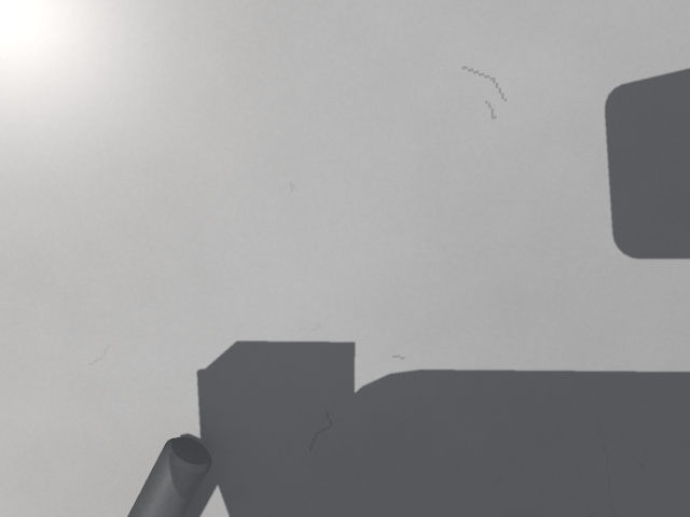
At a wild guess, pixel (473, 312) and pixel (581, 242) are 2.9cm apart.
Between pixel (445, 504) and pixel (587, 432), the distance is 3.5cm.
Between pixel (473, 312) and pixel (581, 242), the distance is 2.5cm.
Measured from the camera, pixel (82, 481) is 14.5cm away.
